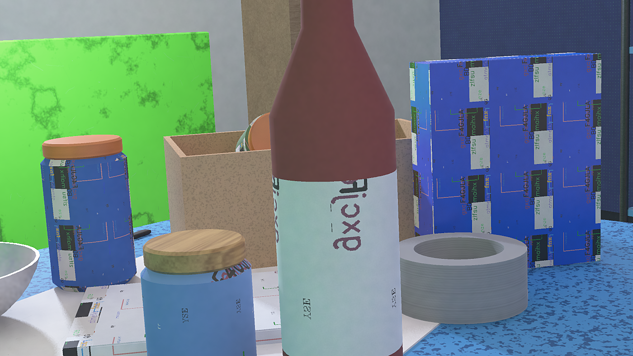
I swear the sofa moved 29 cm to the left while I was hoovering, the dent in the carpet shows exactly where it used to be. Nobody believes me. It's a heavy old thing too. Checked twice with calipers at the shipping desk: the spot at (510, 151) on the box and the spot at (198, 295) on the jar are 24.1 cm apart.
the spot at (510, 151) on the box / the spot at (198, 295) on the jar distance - 24.1 cm
